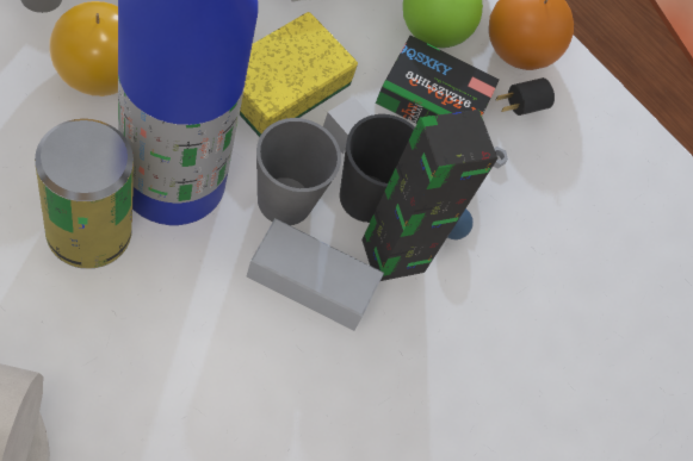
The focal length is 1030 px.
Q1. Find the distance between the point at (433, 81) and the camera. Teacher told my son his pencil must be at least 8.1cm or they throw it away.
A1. 92cm

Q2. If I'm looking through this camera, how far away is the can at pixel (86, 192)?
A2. 70.4cm

